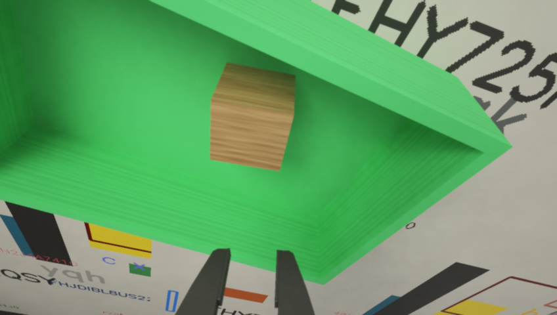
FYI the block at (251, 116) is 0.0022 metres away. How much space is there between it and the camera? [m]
About 0.127 metres, going by the photo. Is 0.0022 metres a typo?

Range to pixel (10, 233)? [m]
It's roughly 0.288 metres from the lens.

